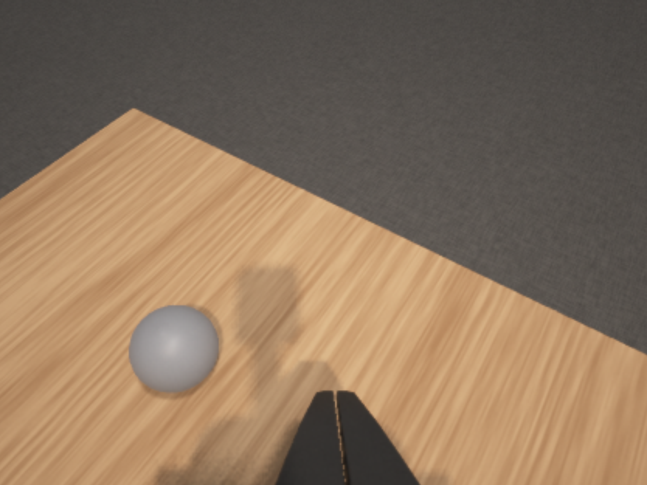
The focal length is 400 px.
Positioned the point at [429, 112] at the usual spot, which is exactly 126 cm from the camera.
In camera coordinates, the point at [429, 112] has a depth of 126 cm.
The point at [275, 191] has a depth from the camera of 23.2 cm.
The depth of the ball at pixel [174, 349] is 14.1 cm.
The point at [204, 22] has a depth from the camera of 164.3 cm.
